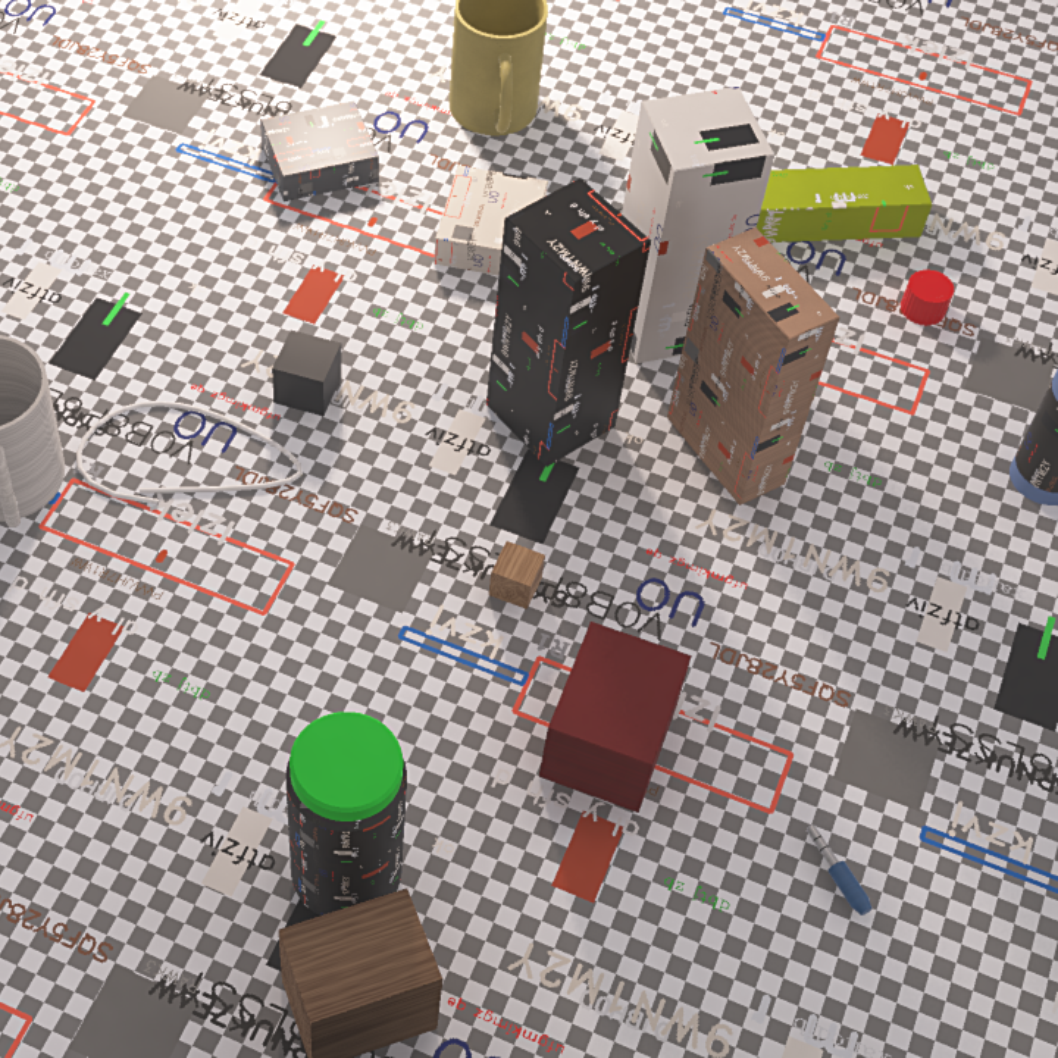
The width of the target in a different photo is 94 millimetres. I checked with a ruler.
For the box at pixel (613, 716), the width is 69 millimetres.
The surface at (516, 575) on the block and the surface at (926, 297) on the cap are 420 millimetres apart.
